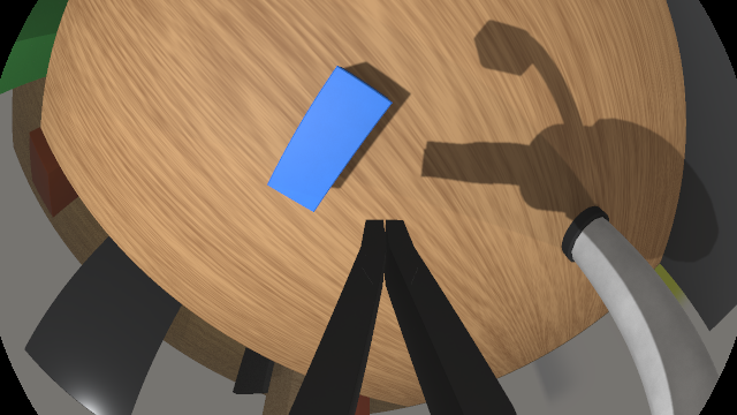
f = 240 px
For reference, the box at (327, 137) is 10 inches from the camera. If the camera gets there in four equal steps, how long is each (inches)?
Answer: 2.5
